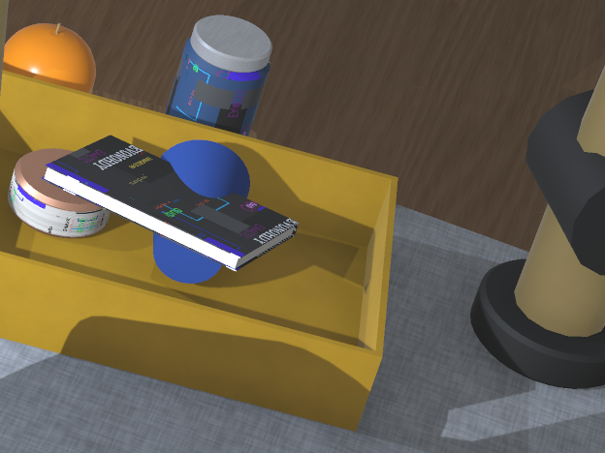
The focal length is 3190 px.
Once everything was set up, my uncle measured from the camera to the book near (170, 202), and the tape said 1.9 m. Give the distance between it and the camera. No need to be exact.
1.9 m
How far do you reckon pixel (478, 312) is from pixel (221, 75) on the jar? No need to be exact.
~0.2 m
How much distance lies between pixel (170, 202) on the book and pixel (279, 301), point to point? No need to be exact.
~0.1 m
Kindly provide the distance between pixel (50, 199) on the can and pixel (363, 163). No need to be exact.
~1.2 m
